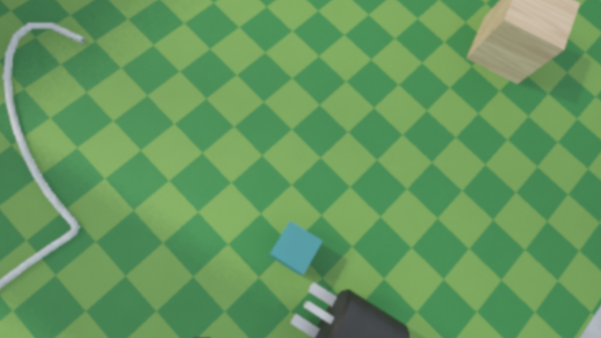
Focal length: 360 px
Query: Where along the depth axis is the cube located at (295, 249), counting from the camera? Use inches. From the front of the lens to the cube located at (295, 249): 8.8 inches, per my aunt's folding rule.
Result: 8.8
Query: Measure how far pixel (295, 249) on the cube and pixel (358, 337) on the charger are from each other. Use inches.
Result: 2.4
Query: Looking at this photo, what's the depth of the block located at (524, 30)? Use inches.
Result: 10.6
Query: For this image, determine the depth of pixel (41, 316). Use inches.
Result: 8.4
